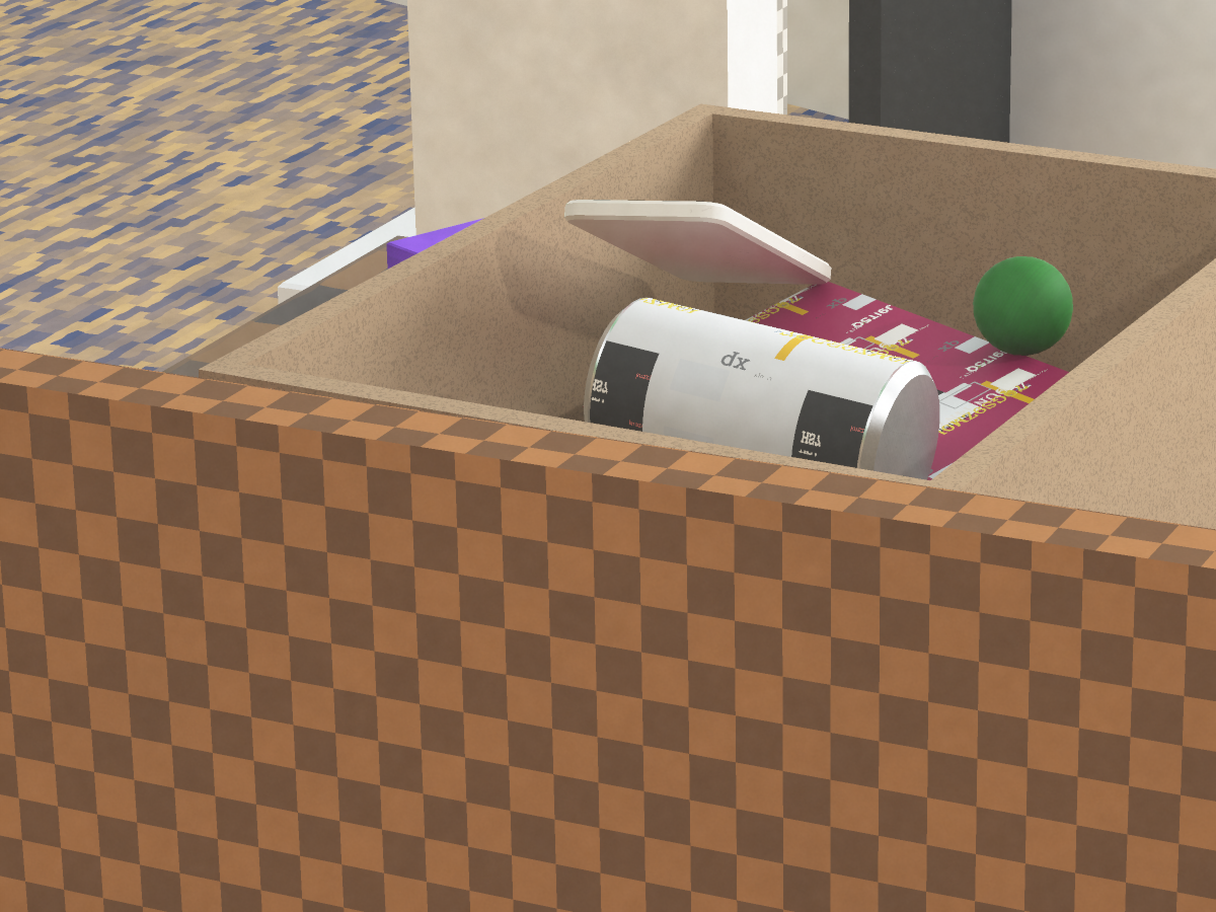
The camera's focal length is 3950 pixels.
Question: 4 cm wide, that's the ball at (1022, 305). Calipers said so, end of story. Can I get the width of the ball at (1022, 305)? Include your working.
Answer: Real span = 4.0 cm (your figure)
No estimate is needed, so the answer is 4.0 cm.
